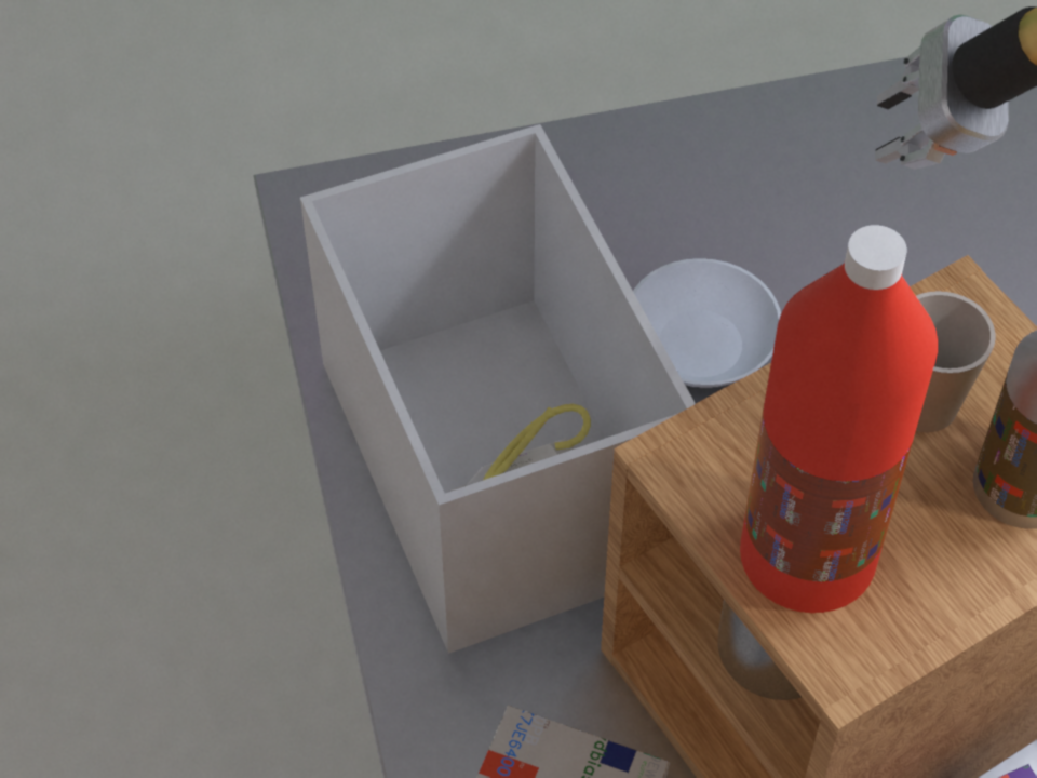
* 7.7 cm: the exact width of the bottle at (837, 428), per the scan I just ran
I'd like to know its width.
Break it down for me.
Physical span ~ 7.7 cm (as stated)
No estimate is needed, so the answer is 7.7 cm.
